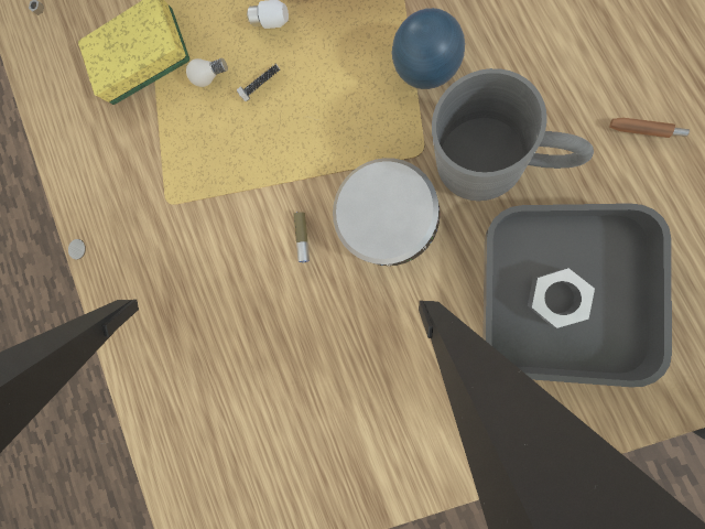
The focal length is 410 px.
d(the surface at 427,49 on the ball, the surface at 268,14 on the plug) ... 6 in.
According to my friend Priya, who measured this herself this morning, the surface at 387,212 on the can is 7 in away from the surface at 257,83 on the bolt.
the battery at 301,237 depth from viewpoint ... 14 in.
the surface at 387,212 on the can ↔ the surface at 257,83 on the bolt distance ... 7 in.
